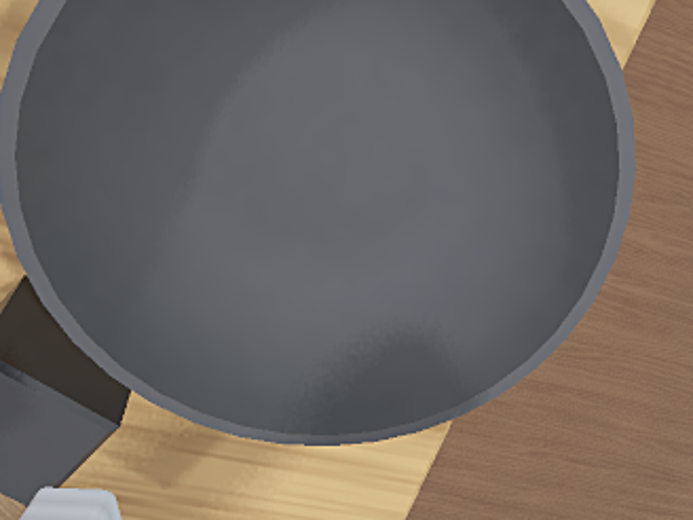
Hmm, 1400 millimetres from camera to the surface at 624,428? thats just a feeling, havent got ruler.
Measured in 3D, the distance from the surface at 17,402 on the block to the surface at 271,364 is 50 millimetres.
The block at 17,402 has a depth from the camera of 161 millimetres.
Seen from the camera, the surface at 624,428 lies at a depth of 1074 millimetres.
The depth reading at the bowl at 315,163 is 167 millimetres.
